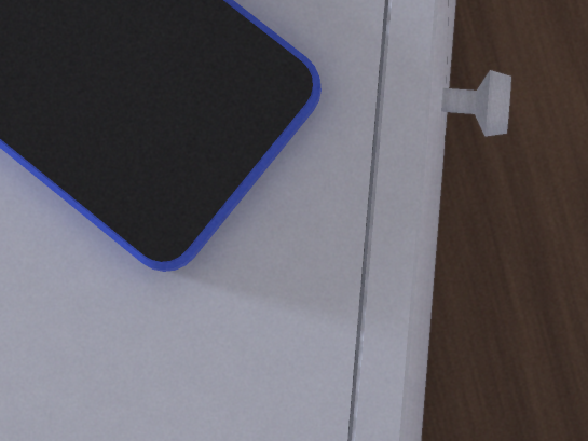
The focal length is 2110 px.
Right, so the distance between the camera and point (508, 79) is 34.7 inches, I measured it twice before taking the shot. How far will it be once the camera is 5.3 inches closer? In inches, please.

29.4

